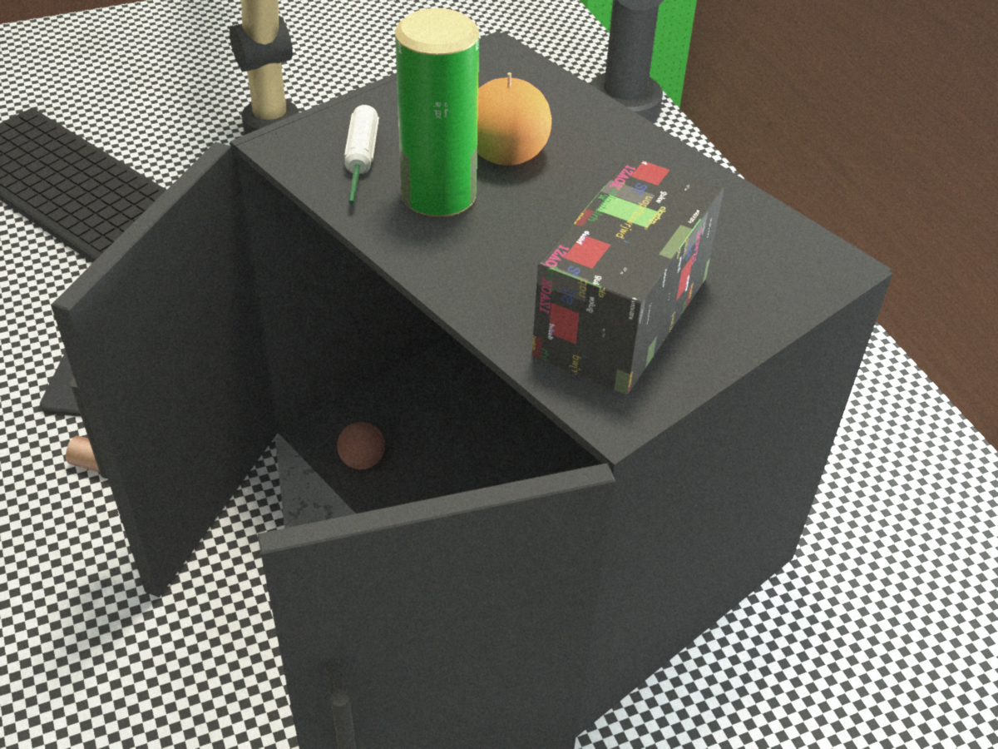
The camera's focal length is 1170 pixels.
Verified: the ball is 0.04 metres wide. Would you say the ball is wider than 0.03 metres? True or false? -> true
